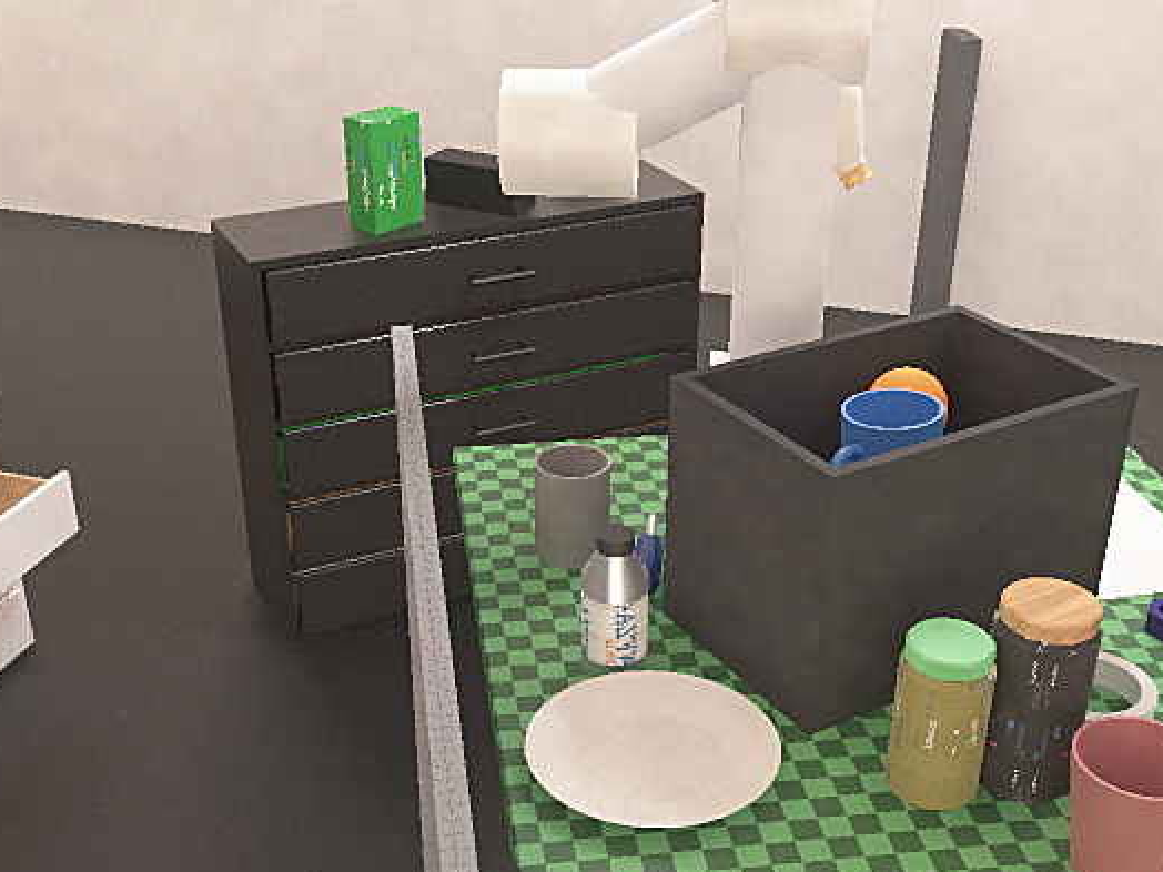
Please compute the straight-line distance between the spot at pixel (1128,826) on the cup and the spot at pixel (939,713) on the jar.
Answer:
approx. 139mm
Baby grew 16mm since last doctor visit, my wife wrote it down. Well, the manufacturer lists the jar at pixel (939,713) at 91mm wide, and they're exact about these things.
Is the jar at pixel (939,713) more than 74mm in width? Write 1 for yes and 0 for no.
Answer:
1
